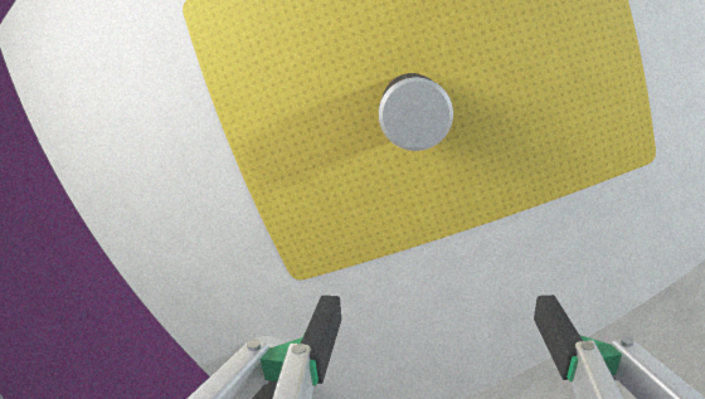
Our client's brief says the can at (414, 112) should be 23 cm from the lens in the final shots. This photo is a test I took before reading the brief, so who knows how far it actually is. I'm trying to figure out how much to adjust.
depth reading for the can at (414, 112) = 37.8 cm
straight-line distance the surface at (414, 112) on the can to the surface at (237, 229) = 32.8 cm
